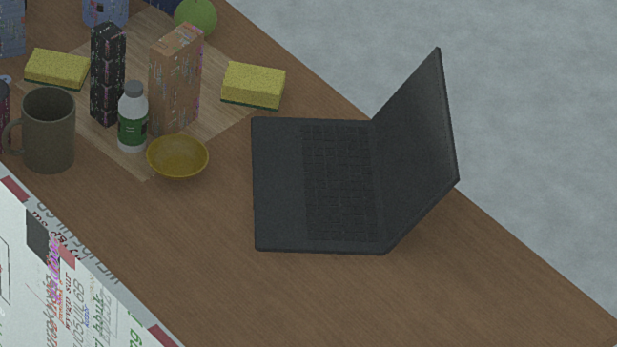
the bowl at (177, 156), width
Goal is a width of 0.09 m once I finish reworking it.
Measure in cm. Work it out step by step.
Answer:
Depth ≈ 288.0 cm
Edge pixels: (146, 156), (208, 156)
Size in the image = 208 − 146 = 62 px
Focal length ≈ 1770 px
Real size = depth × size in the image ÷ focal length = 288.0 × 62 ÷ 1770 = 10.1 cm
